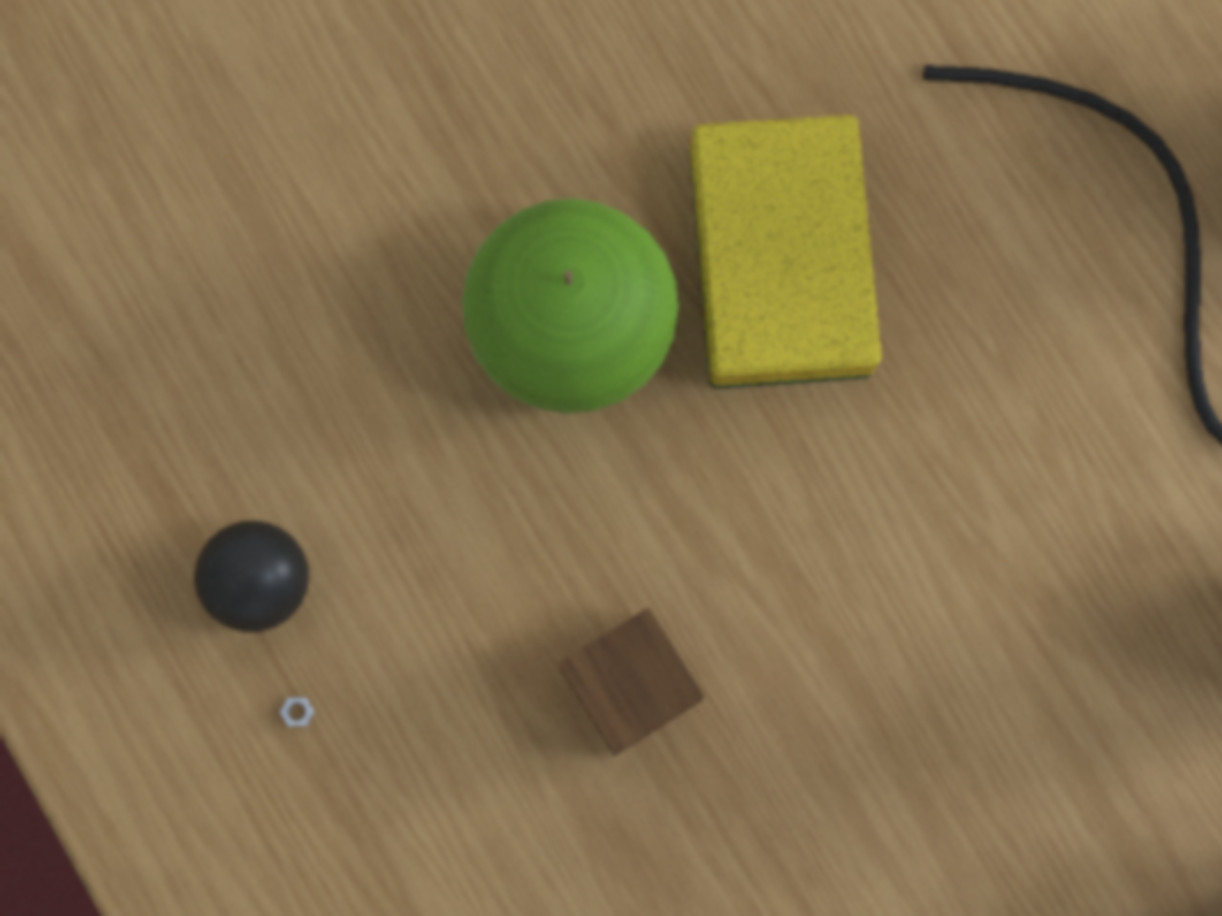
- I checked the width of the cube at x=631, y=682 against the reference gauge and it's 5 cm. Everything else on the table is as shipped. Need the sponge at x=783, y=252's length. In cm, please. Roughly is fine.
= 13
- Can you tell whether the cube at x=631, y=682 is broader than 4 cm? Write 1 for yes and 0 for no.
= 1
